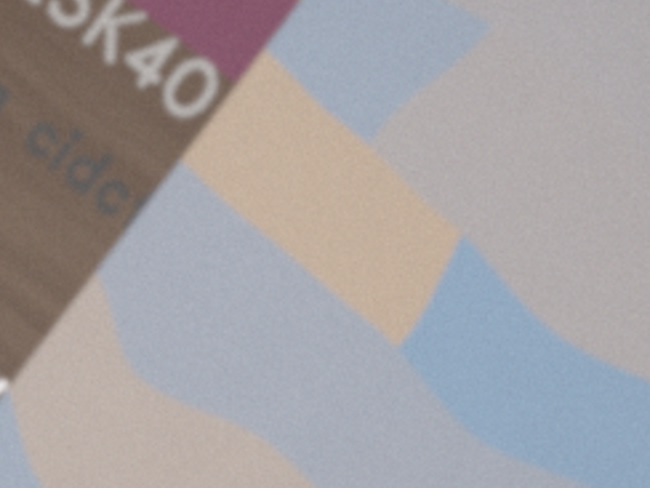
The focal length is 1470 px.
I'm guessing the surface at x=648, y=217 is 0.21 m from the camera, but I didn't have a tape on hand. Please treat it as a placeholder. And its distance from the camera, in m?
Approximately 0.172 m
